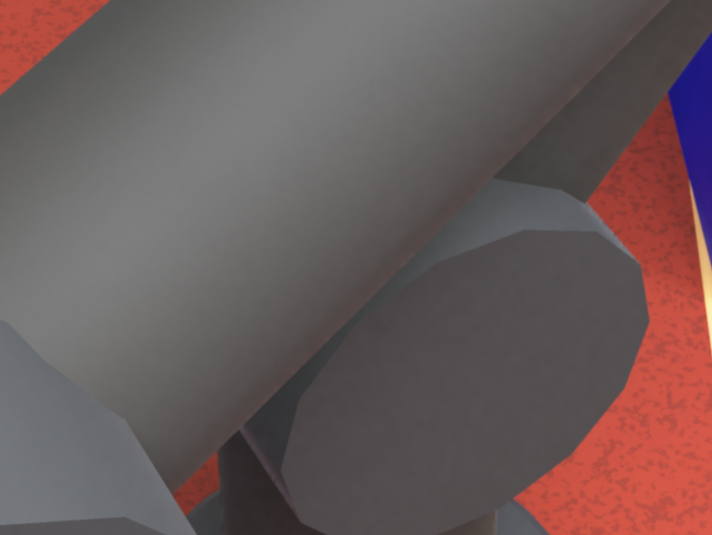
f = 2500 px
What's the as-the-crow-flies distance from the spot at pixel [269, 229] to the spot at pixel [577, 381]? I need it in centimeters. 17 centimetres
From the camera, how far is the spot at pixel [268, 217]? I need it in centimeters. 42.3 centimetres
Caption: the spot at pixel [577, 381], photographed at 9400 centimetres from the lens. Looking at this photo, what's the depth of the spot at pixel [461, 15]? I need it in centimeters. 44.3 centimetres
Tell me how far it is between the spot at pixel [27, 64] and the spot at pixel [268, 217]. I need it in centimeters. 49.8 centimetres
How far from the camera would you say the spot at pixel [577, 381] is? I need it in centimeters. 9400 centimetres can't be right. It looks like about 57.7 centimetres.
